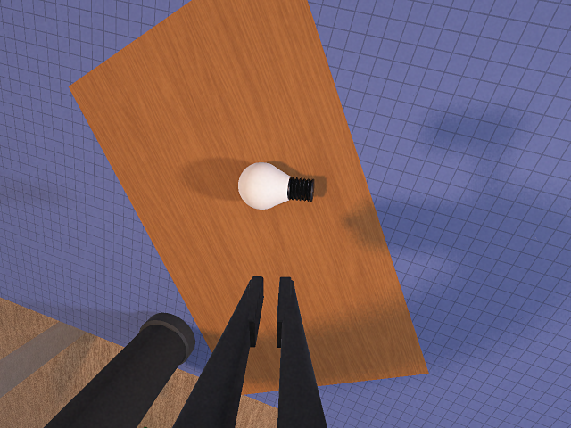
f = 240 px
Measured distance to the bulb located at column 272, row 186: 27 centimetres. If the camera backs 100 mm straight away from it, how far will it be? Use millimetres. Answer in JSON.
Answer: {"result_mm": 370}
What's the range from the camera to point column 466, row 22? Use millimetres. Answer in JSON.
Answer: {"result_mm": 237}
